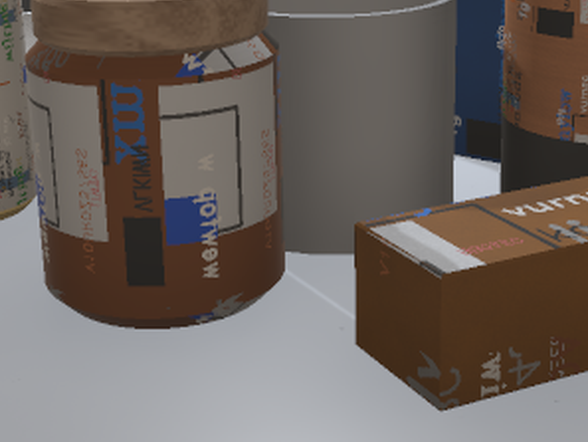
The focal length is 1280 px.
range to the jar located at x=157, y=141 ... 34.3cm
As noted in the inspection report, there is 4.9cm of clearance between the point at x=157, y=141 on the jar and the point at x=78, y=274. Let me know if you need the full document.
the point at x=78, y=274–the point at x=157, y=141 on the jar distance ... 4.9cm
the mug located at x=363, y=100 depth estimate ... 40.4cm
